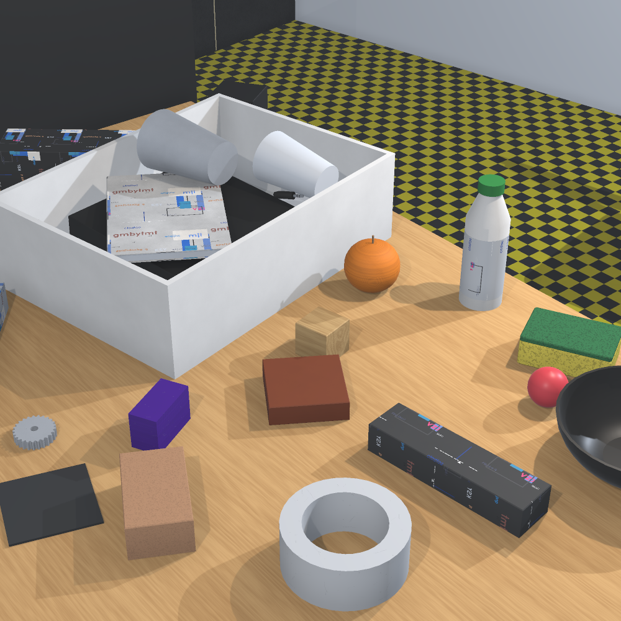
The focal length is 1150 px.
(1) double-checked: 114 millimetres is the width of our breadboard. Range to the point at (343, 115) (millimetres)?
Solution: ~4058 millimetres
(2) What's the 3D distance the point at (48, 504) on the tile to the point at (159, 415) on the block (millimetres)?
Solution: ~134 millimetres
